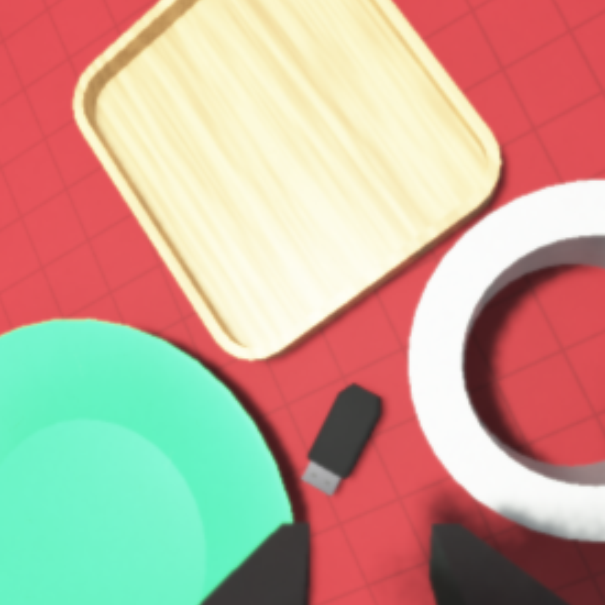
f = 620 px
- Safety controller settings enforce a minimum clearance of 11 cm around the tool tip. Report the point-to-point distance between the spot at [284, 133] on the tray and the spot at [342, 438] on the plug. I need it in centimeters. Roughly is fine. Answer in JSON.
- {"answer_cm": 13}
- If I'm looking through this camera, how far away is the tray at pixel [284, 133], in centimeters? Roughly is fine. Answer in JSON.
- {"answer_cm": 27}
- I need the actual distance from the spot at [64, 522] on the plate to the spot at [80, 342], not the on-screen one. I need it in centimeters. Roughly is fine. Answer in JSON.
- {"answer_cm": 8}
